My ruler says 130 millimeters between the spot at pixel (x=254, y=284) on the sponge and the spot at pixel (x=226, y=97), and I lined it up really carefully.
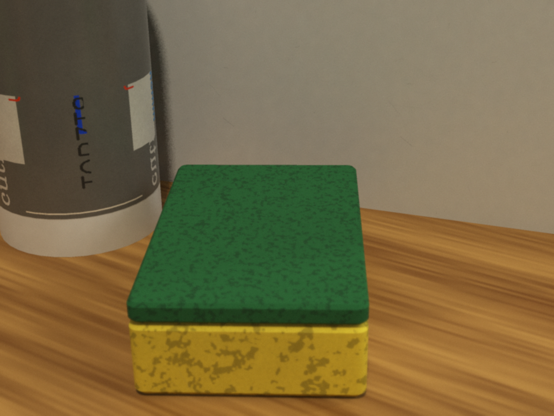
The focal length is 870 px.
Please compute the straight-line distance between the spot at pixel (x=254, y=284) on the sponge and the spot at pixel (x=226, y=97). I get 130 millimeters.
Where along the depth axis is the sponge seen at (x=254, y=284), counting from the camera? That's 229 millimeters.
